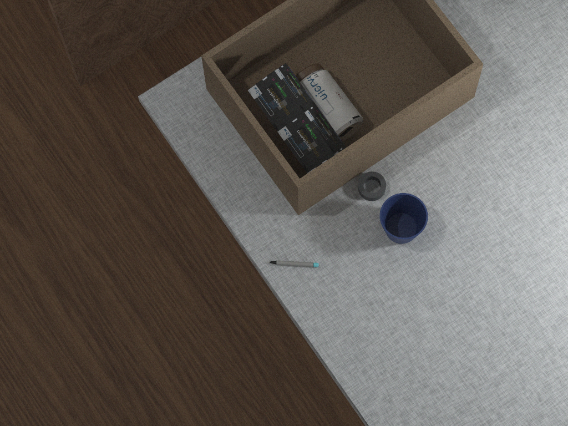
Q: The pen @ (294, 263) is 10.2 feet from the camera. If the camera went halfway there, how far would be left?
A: 5.1 feet
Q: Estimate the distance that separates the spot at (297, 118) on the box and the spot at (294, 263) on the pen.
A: 0.9 feet
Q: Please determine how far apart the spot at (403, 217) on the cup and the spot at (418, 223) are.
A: 0.1 feet
